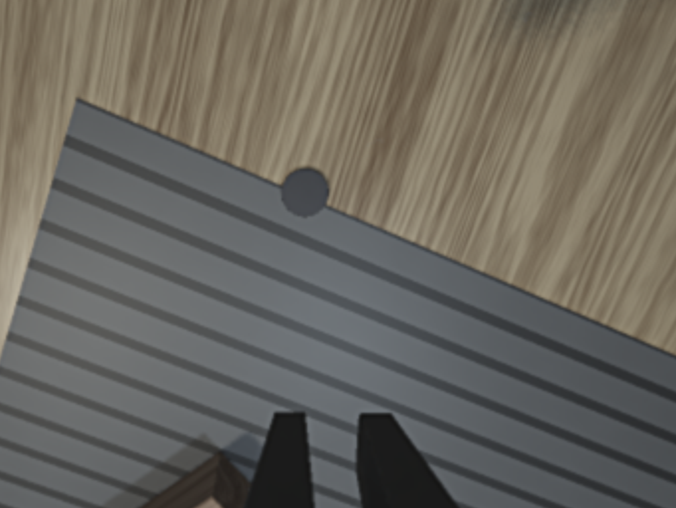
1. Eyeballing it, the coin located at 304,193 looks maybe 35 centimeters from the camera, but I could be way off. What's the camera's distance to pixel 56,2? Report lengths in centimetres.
27.8 centimeters
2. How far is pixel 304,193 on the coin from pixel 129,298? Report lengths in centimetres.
11.2 centimeters
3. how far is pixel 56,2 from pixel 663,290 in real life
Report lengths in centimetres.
34.5 centimeters
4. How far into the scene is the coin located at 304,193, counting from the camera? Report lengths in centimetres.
30.8 centimeters
